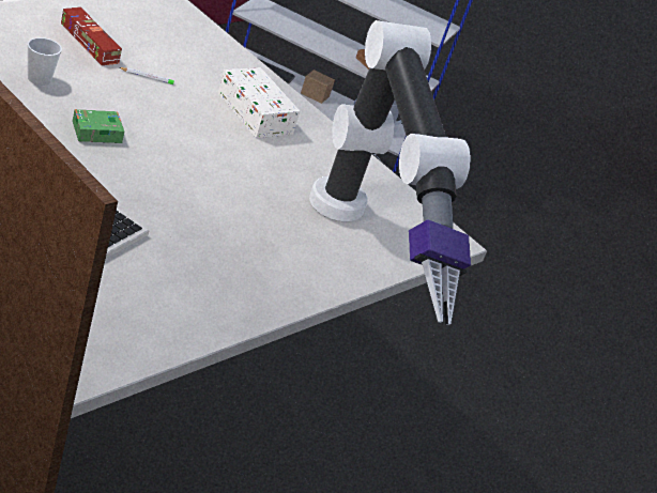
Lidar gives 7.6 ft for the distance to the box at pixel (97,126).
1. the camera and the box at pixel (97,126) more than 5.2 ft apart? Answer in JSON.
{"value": true}
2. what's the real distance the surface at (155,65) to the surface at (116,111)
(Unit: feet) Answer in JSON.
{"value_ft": 0.9}
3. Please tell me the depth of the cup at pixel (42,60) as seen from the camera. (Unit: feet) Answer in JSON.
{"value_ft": 7.8}
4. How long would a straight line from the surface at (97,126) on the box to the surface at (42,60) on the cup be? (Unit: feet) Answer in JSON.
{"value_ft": 0.6}
